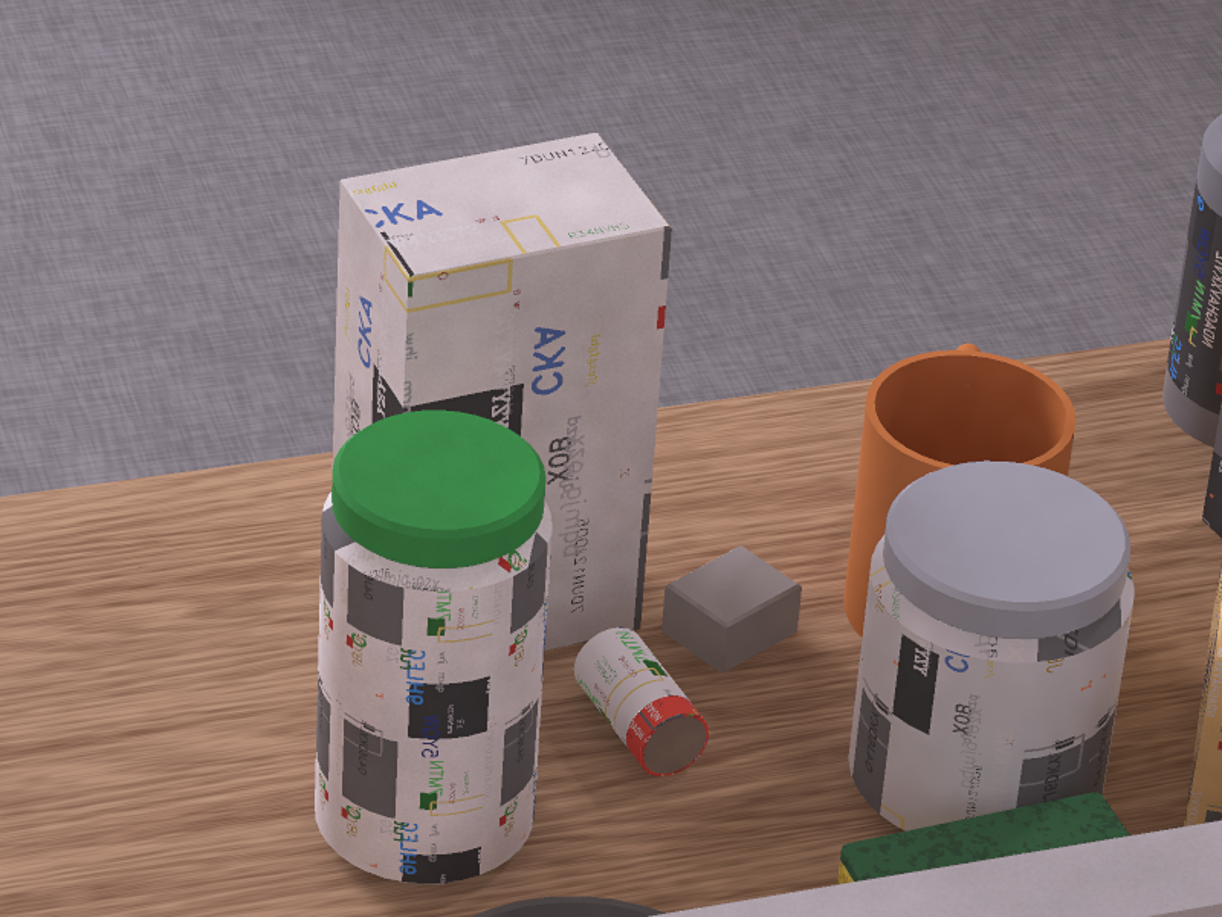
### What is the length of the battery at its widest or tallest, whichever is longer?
Along its longest axis, the battery measures 0.06m.

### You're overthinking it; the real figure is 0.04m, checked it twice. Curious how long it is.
The span of the battery along its longest direction is 0.04m.

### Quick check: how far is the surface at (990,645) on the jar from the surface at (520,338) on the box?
The segment joining the surface at (990,645) on the jar and the surface at (520,338) on the box has a length of 0.13m.

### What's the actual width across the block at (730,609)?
The physical width of the block at (730,609) comes out to 0.03m.

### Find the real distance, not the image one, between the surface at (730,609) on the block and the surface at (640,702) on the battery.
The straight-line distance between the surface at (730,609) on the block and the surface at (640,702) on the battery is 0.05m.

